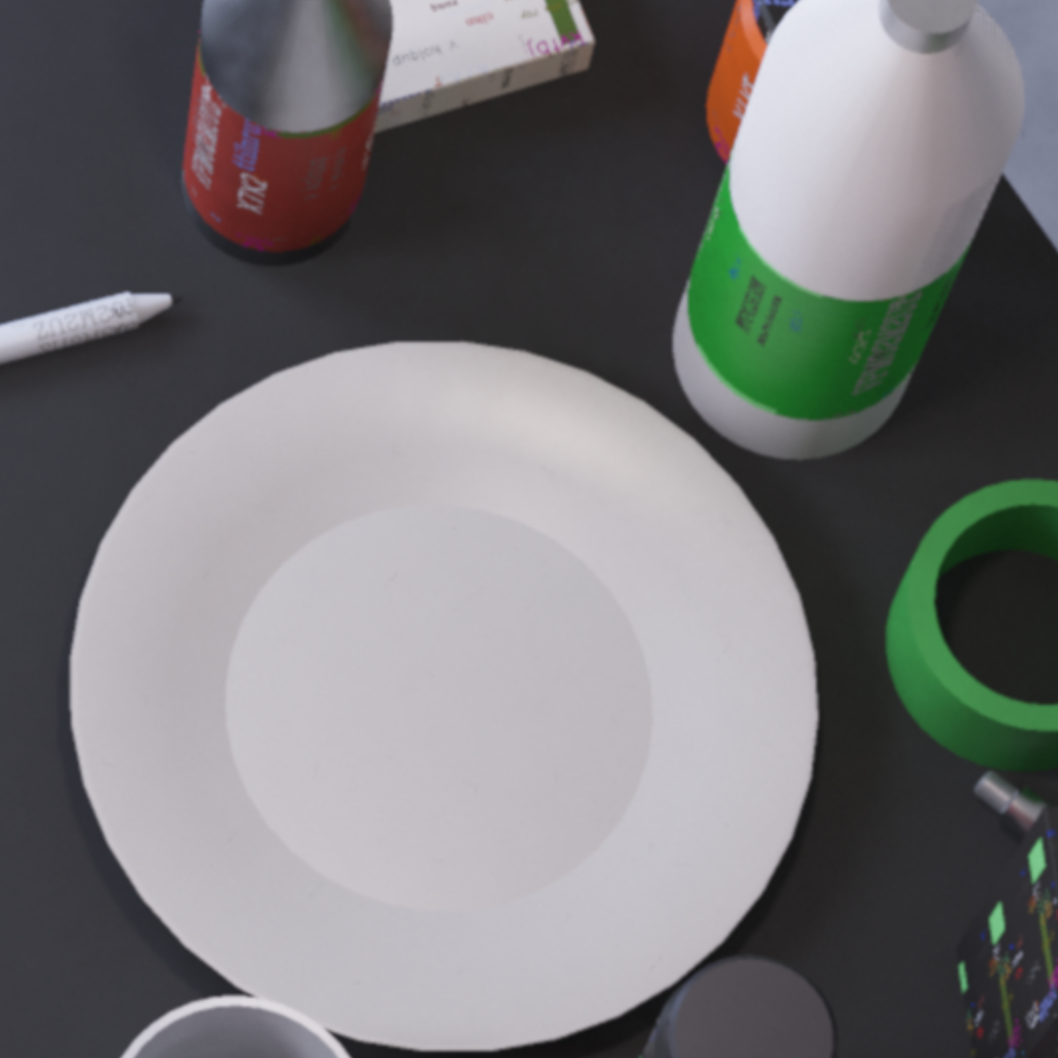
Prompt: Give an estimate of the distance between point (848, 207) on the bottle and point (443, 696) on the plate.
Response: roughly 0.27m

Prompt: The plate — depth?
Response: It's roughly 2.18m from the lens.

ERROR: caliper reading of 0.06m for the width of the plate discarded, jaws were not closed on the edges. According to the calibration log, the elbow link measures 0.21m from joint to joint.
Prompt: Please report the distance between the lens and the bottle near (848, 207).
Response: The bottle near (848, 207) sits about 2m away.

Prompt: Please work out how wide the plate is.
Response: It's about 0.27m across.

